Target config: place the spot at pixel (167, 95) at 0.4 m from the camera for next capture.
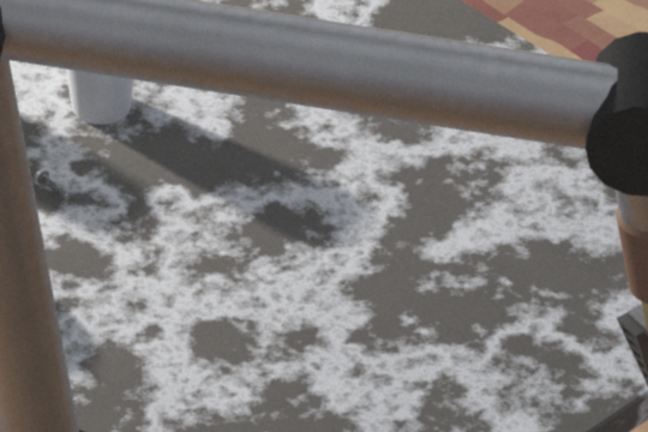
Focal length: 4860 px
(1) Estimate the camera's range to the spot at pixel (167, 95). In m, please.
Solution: 3.82 m.
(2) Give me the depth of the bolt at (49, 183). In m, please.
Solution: 3.72 m.
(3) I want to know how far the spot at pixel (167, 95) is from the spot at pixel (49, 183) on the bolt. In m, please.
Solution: 0.15 m.
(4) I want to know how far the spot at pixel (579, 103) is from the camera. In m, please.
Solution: 2.91 m.
